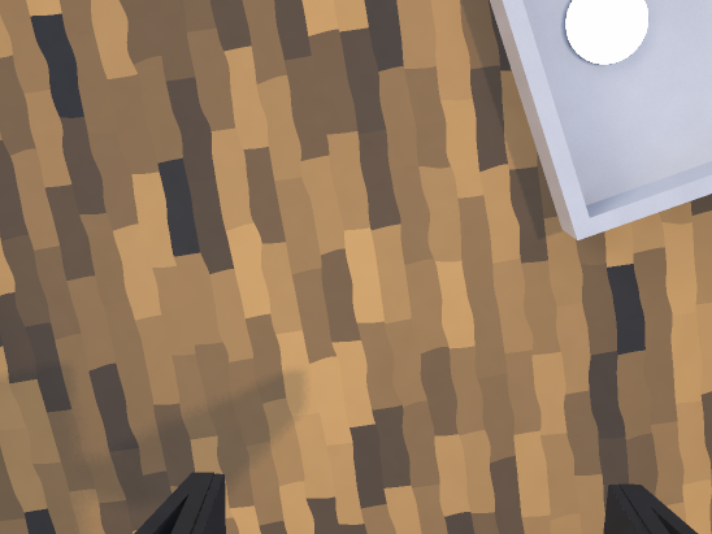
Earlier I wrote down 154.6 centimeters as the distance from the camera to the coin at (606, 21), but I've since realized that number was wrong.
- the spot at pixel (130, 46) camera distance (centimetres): 25.7
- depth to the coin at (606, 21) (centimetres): 24.8
